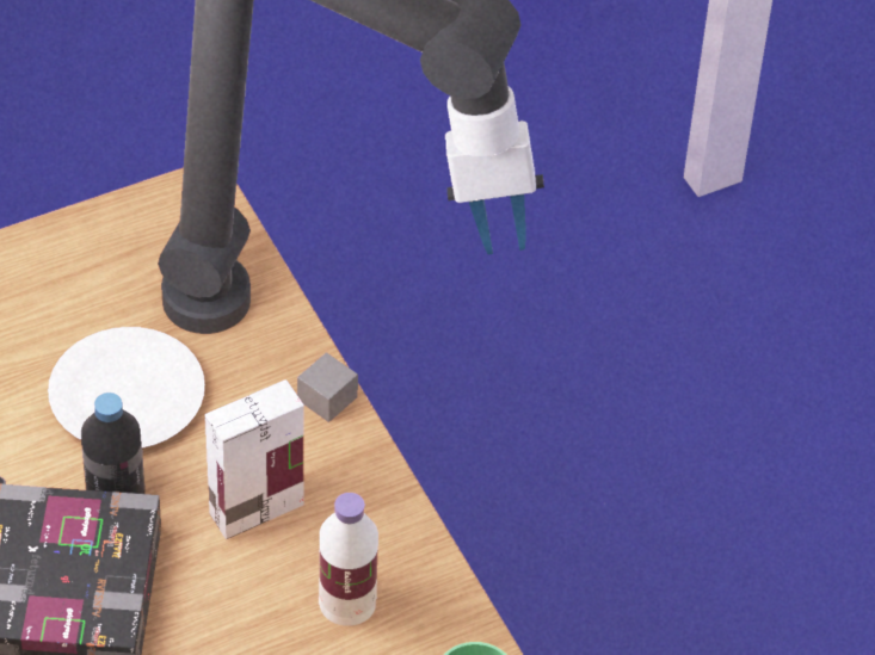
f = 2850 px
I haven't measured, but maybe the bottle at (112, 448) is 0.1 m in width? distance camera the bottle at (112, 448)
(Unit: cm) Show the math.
Actual span ≈ 6.3 cm
Opposite edges: (81, 446), (140, 442)
Apparent span = √((140 - 81)² + (446 - 442)²) = 59 px
Distance = focal length × actual span / apparent span = 2850 × 6.3 / 59 = 304.3 cm
